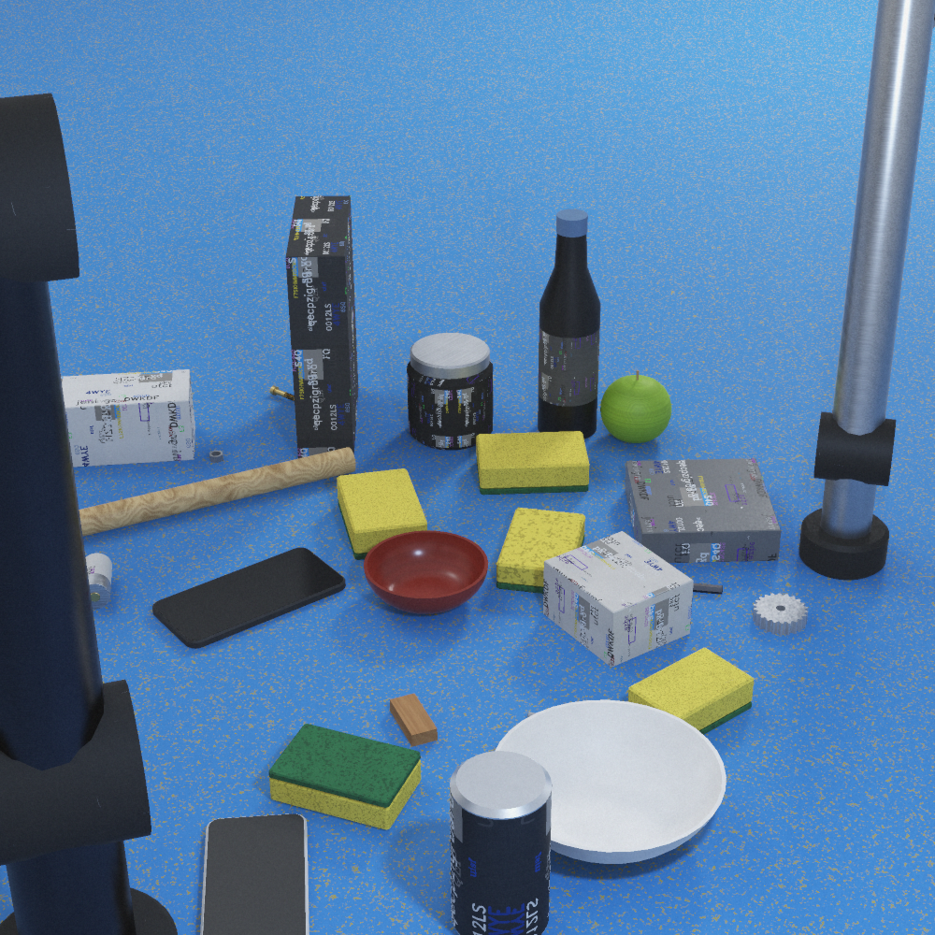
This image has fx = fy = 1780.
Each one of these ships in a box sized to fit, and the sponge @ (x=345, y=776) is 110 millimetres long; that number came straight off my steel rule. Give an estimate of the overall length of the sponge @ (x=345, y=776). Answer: 110 millimetres.
